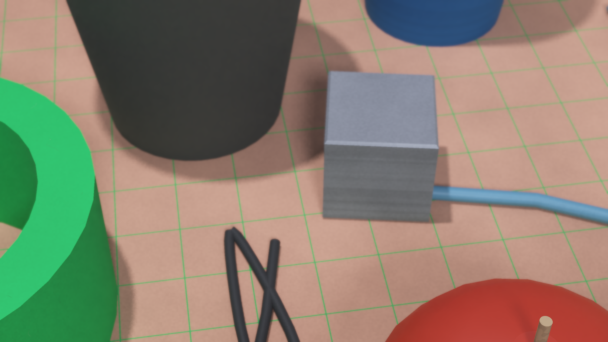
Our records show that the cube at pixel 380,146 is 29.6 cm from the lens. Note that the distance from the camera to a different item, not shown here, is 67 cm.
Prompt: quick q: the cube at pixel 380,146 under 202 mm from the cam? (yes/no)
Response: no

